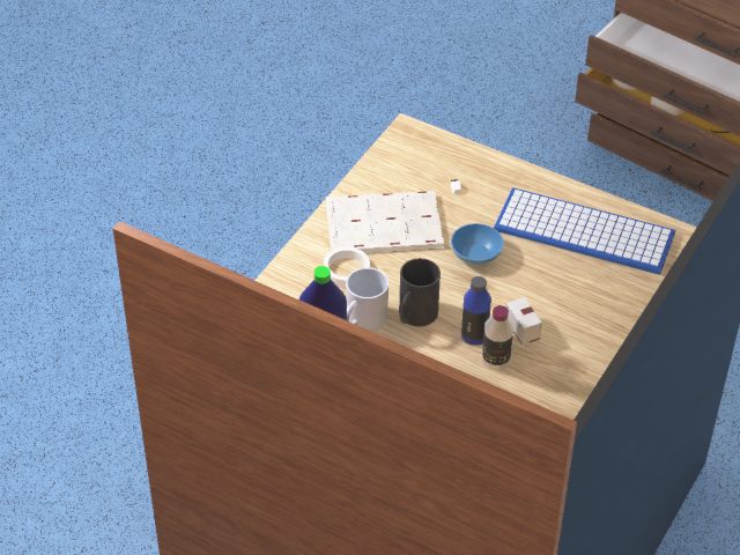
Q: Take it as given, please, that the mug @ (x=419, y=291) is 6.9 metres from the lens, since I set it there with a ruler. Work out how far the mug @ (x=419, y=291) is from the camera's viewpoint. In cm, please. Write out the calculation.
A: Depth = 690.0 cm (as stated)
There's nothing to calculate: the depth is 690.0 cm.
